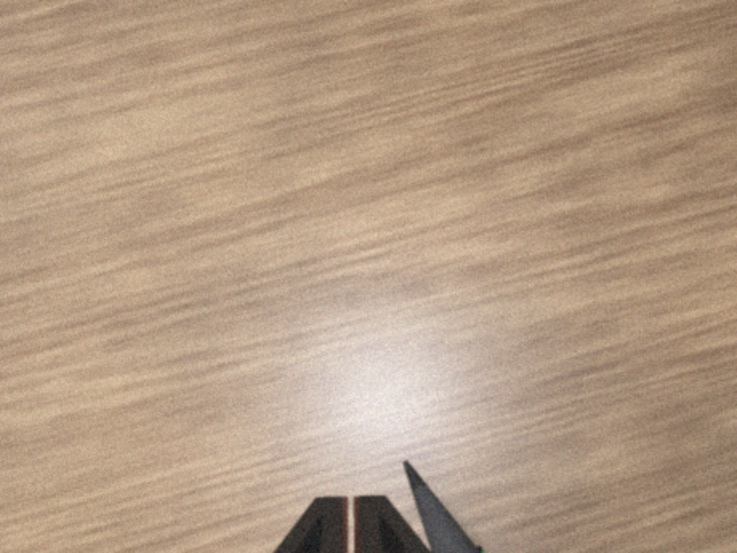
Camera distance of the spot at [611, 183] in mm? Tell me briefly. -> Estimated at 235 mm.
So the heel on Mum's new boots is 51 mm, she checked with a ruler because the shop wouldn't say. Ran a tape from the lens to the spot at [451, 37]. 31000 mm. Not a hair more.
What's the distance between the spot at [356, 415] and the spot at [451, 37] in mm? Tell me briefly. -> Roughly 133 mm in a straight line.
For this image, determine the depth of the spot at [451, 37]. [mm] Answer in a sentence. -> Roughly 240 mm. The 31000 mm figure must have the wrong number or unit.
